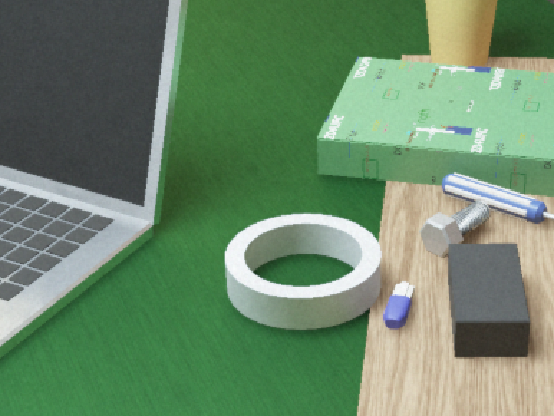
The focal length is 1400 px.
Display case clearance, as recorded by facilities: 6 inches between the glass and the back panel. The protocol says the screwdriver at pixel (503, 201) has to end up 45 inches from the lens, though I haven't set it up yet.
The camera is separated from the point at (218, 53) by 49 inches.
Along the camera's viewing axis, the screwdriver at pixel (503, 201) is 38 inches out.
